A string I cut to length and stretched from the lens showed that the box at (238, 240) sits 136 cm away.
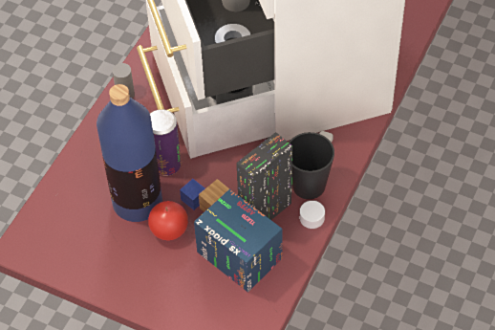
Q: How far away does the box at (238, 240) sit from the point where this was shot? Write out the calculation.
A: Depth = 136.0 cm (as stated)
Answer: 136.0 cm
